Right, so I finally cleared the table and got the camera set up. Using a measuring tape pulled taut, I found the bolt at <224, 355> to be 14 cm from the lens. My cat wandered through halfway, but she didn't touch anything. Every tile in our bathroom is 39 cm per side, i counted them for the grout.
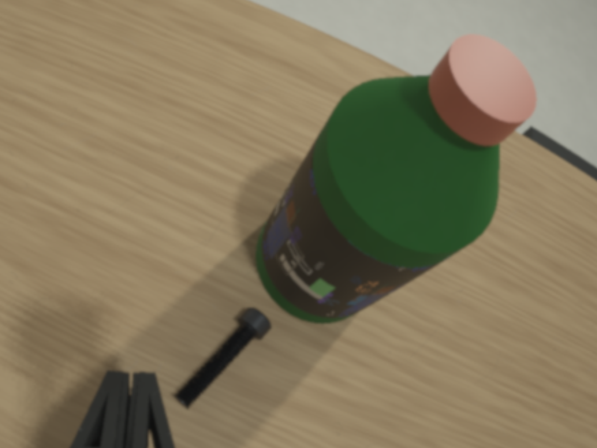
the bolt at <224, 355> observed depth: 14 cm
